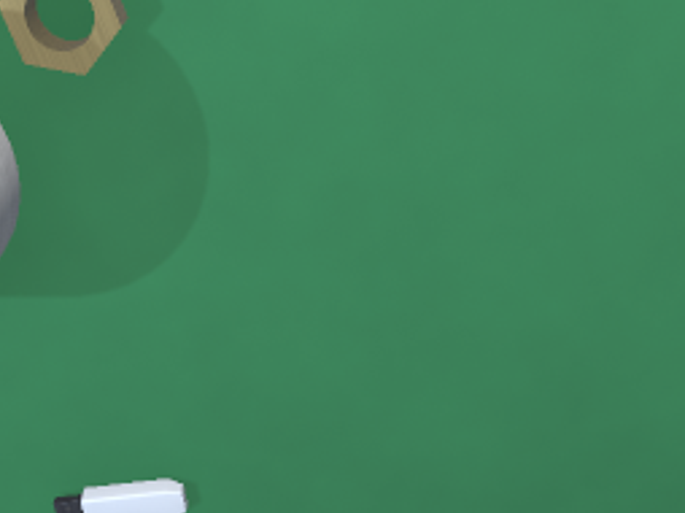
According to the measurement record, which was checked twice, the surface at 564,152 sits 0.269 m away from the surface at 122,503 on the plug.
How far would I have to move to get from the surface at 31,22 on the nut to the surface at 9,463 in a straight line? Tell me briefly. 0.223 m
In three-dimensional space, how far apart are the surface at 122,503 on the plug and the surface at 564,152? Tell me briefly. I'll go with the given 0.269 m.
